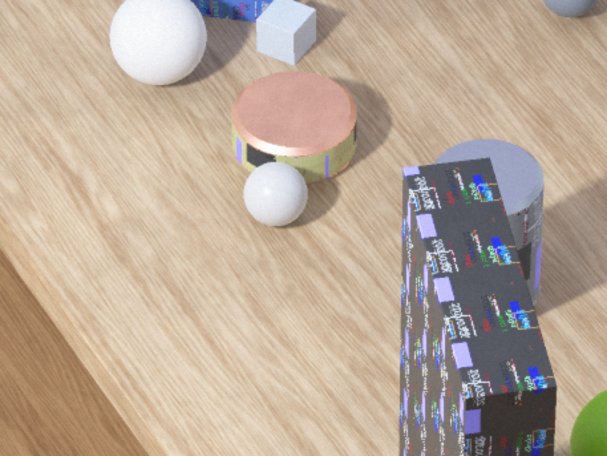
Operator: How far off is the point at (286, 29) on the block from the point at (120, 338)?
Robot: 0.29 m
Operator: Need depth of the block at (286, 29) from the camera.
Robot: 3.32 m
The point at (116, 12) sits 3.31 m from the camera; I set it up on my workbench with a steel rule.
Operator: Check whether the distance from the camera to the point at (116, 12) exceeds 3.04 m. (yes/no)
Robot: yes
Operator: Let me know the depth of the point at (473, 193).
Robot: 2.82 m
